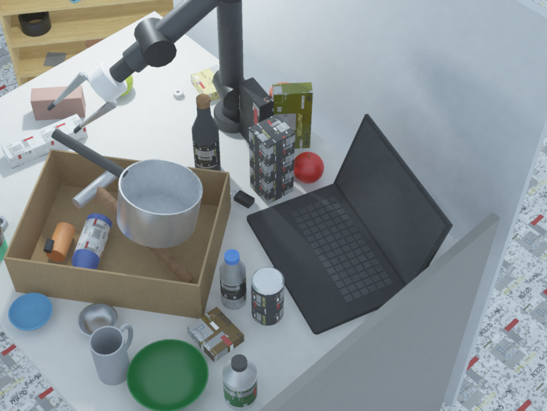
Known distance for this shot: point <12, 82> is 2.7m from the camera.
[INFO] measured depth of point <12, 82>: 2.7m
